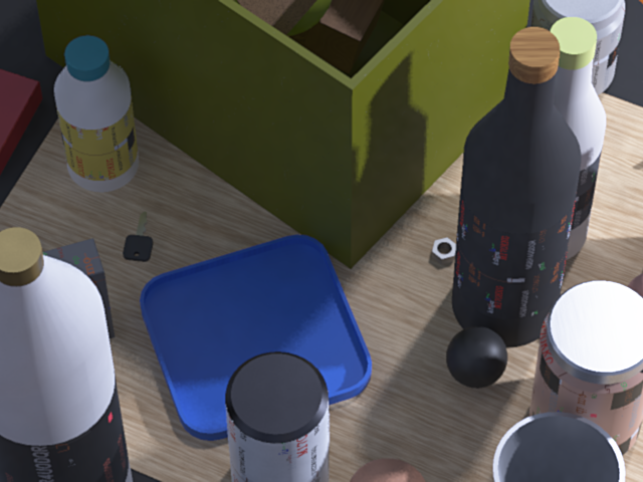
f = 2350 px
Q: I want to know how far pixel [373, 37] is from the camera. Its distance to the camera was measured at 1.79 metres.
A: That's given as 1.79 metres.
